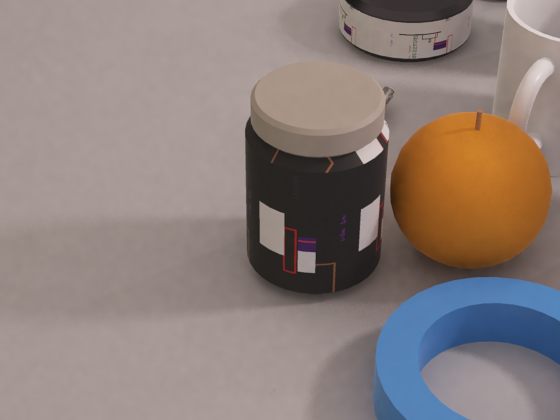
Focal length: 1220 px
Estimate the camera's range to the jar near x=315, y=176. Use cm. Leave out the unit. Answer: 54.4
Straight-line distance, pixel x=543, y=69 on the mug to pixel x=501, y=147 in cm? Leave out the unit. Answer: 7.2
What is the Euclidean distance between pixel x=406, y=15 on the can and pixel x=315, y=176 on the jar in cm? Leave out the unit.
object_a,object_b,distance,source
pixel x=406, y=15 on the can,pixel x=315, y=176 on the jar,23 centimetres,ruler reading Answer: 23
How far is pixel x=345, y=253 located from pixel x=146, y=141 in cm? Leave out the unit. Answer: 16.9
